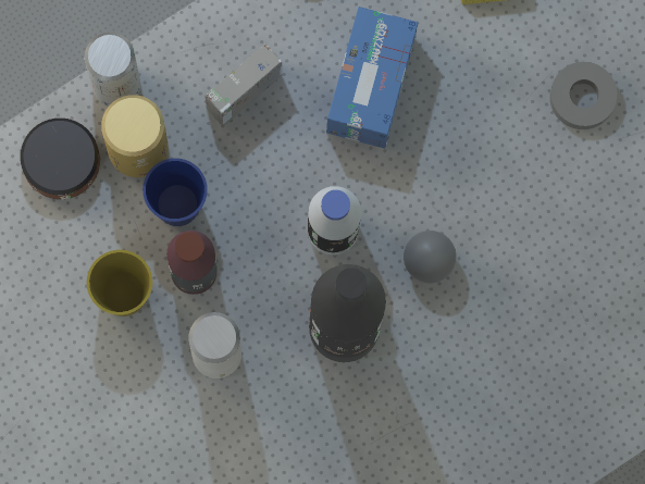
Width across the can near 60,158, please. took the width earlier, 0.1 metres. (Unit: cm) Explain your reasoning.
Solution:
Actual size ≈ 10.0 cm (from the question)
Answer: 10.0 cm
